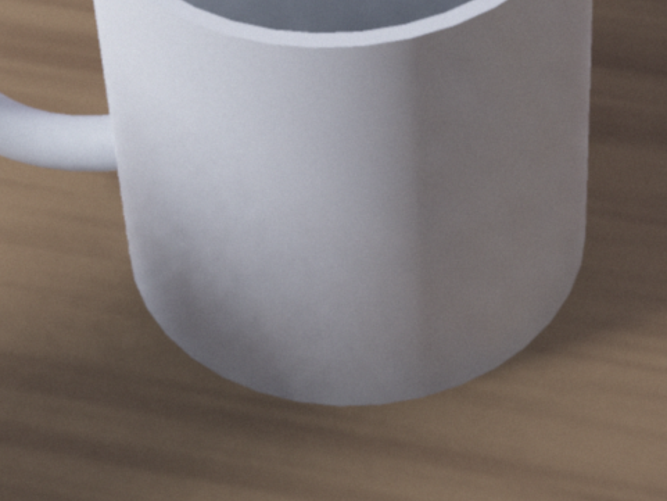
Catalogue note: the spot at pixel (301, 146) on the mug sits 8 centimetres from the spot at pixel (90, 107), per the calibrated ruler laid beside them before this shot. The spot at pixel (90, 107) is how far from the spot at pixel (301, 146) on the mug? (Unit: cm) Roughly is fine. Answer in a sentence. The vector from the spot at pixel (301, 146) on the mug to the spot at pixel (90, 107) has a length of 8 centimetres.
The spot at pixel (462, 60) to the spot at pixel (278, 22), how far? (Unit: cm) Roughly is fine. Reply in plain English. Straight-line distance, the spot at pixel (462, 60) to the spot at pixel (278, 22): 7 centimetres.
